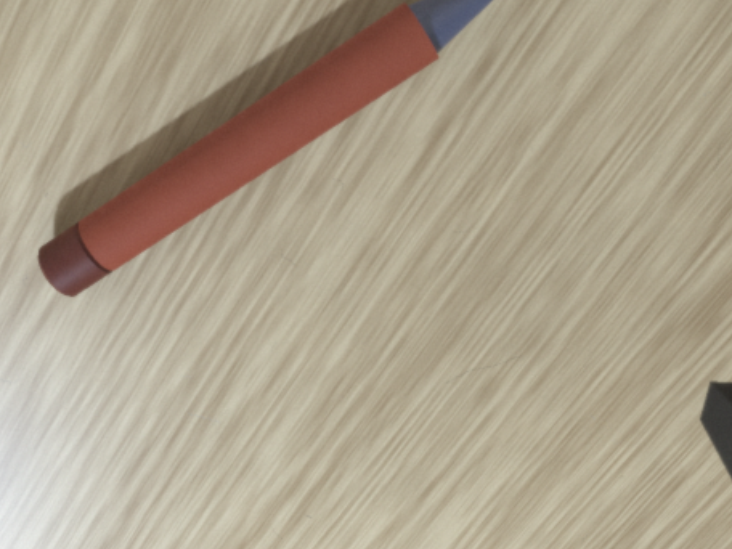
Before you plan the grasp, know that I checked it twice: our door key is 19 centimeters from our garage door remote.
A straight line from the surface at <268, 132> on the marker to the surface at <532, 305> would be 9 centimeters long.
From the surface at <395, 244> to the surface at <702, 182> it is 8 centimeters.
